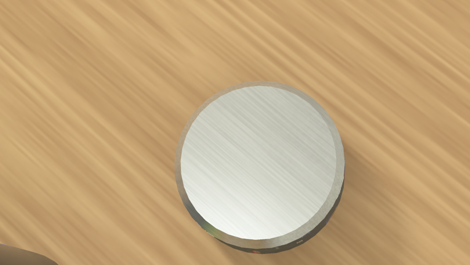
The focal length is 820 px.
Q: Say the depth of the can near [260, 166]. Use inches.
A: 15.8
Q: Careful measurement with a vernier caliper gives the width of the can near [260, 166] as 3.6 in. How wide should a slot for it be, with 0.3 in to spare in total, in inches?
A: 3.9
